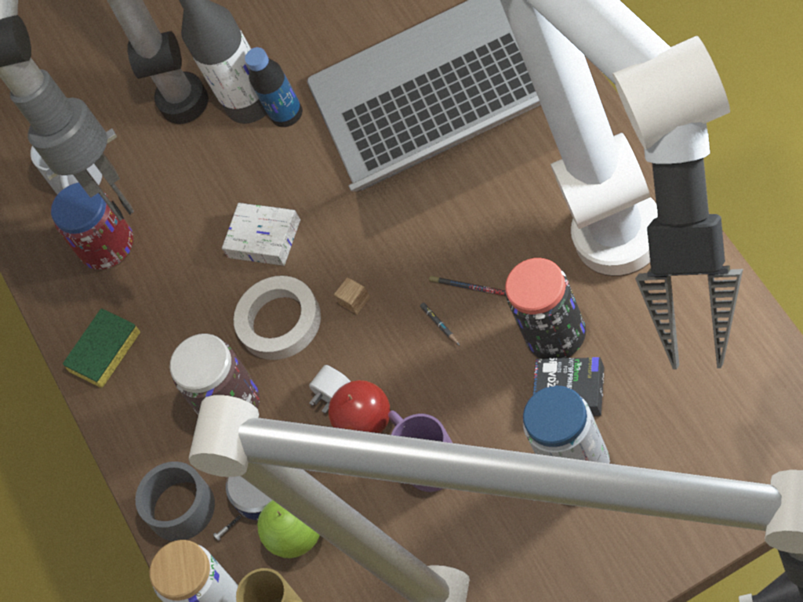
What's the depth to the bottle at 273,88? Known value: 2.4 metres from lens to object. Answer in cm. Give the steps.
Depth = 240.0 cm (from the question)
So the depth is 240.0 cm.
